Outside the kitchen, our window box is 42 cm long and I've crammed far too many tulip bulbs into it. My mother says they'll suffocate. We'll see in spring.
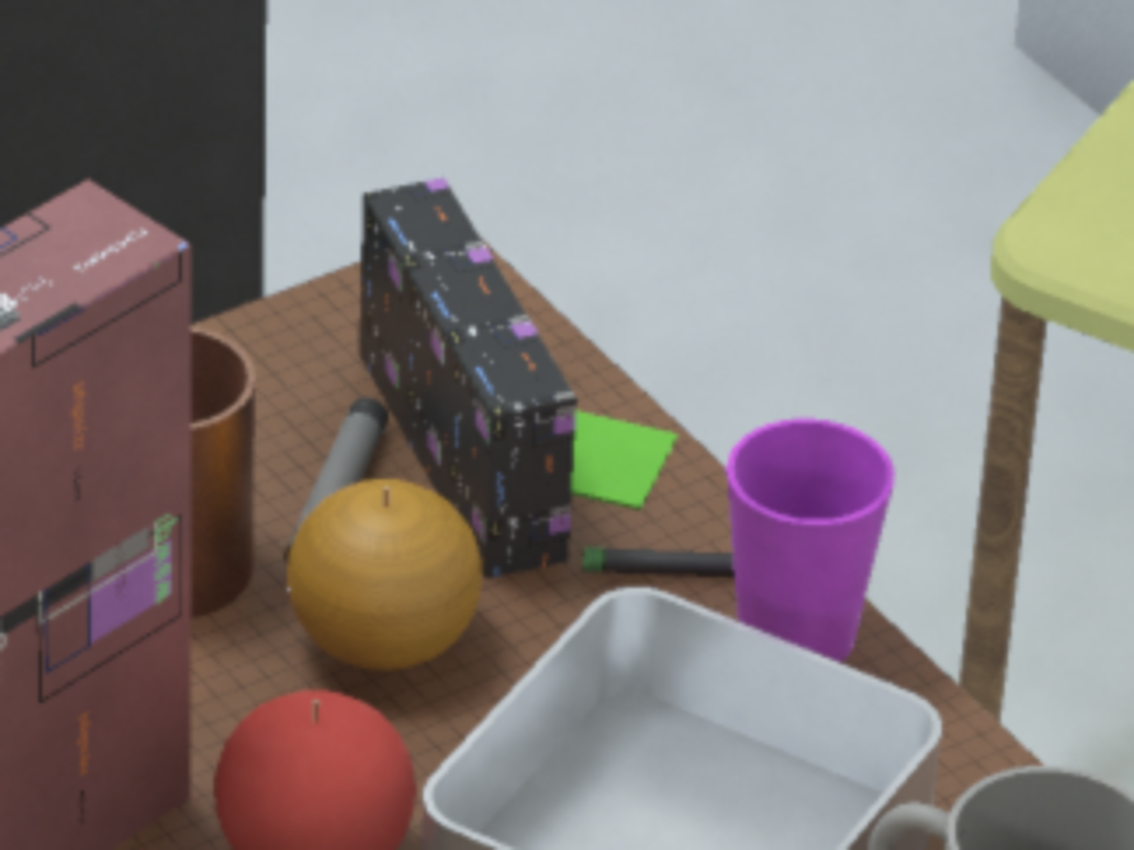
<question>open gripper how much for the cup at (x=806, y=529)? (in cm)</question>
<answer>about 6 cm</answer>
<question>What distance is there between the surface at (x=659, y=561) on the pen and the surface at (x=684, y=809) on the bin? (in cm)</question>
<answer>about 15 cm</answer>
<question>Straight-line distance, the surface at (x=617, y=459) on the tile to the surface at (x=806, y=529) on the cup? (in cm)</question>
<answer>about 19 cm</answer>
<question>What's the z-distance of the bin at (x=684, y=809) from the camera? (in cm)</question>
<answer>about 253 cm</answer>
